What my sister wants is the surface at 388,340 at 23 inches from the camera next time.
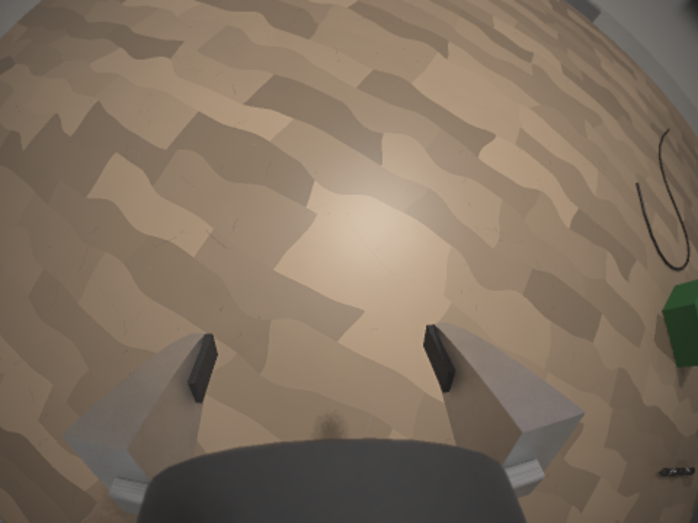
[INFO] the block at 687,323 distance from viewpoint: 9 inches
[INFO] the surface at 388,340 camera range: 8 inches
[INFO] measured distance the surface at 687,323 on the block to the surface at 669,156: 12 inches
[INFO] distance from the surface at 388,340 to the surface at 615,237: 10 inches
